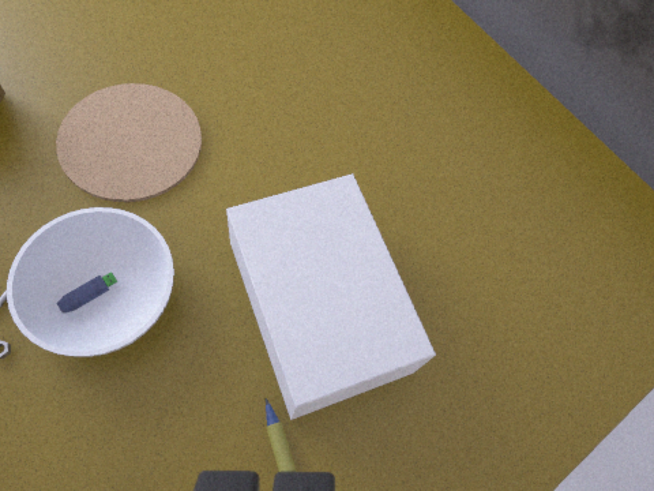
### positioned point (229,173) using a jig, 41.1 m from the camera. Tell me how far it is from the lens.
About 41.1 cm, going by the photo. Is 41.1 m a typo?

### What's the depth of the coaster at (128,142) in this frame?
40.8 cm

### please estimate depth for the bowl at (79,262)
36.4 cm

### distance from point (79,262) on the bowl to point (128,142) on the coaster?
10 cm

